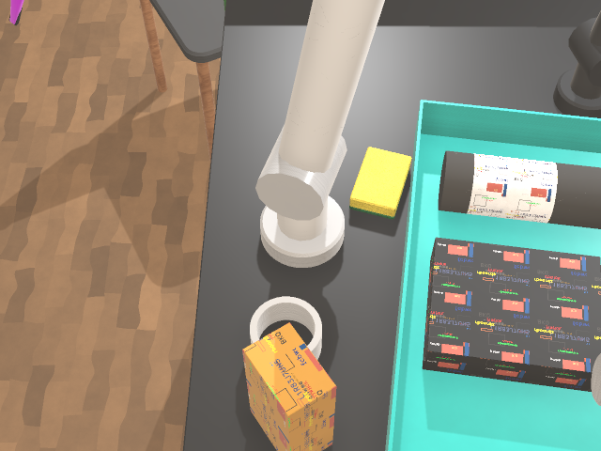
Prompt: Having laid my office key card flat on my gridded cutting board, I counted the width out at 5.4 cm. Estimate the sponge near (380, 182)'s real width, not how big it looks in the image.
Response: For the sponge near (380, 182), the width is 7 cm.

